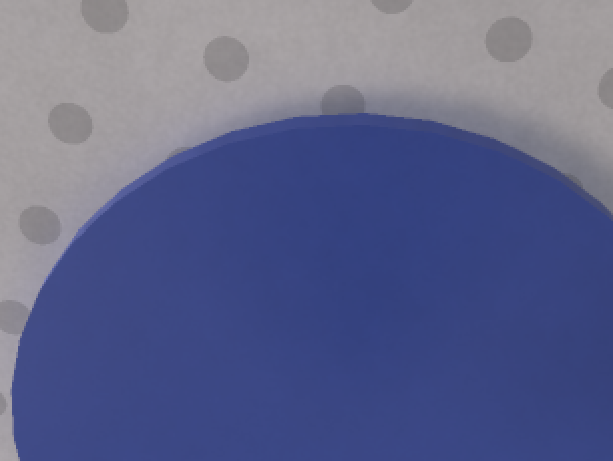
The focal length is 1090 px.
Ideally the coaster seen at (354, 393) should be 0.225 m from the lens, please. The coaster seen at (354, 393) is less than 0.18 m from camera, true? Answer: Yes.
